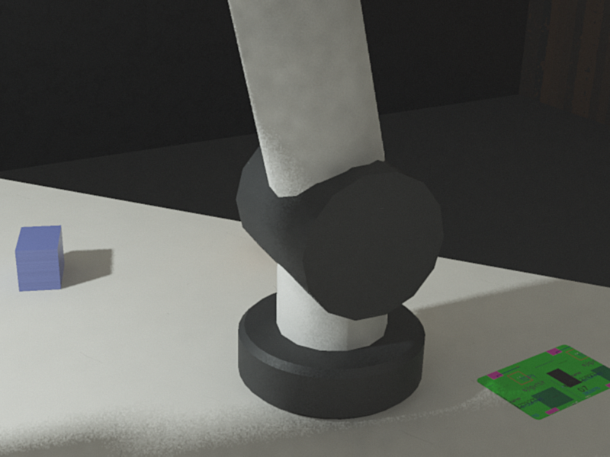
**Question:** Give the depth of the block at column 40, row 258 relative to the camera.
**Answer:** Approx. 70.7 centimetres.

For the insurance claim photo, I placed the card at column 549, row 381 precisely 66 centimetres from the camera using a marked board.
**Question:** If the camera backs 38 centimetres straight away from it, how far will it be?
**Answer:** 104 centimetres.

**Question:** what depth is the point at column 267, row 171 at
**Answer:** Approx. 59.9 centimetres.

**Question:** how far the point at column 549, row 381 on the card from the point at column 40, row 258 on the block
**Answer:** Approx. 40.2 centimetres.

